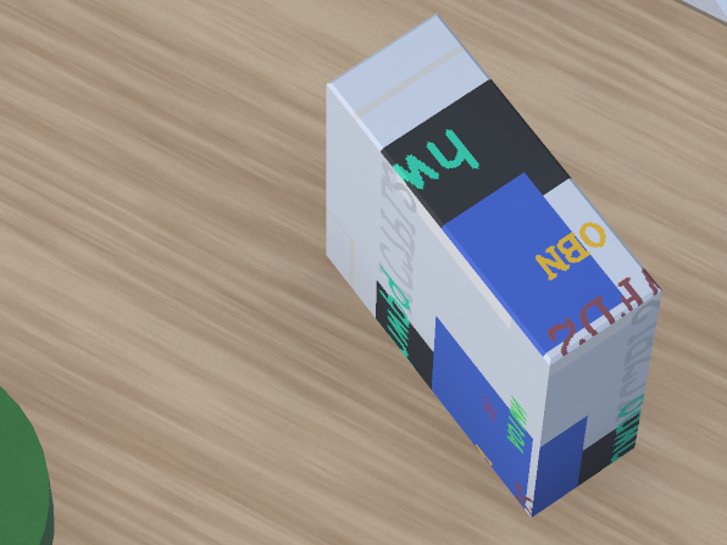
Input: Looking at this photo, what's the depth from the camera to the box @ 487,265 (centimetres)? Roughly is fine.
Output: 90
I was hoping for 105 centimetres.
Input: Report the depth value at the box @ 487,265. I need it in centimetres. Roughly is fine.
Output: 90
